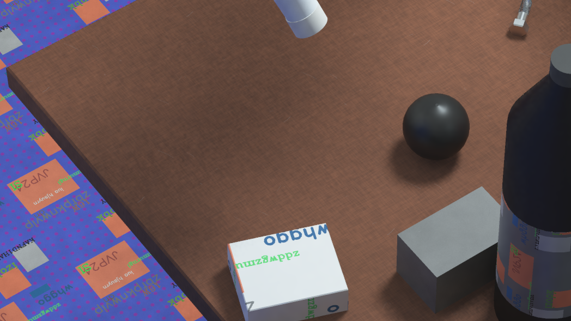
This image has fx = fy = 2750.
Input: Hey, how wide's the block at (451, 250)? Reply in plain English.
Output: Probably around 0.09 meters.
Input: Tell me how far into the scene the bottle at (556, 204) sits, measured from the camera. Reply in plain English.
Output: Maybe 2.13 meters.
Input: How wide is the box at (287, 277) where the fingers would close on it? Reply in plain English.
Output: Around 0.09 meters across.
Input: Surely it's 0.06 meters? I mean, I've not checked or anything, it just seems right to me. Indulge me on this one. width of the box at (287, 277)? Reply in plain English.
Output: 0.09 meters wide.
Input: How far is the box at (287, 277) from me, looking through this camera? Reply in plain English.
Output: Estimated at 2.29 meters.
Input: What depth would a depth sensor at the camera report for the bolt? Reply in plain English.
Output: The bolt sits about 2.48 meters away.
